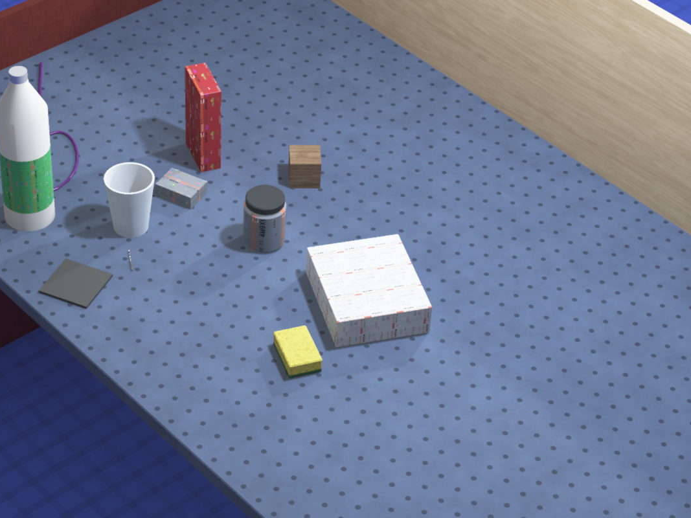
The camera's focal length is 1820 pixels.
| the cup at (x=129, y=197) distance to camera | 310 cm |
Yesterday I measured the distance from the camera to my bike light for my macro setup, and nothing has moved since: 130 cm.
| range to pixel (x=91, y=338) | 298 cm |
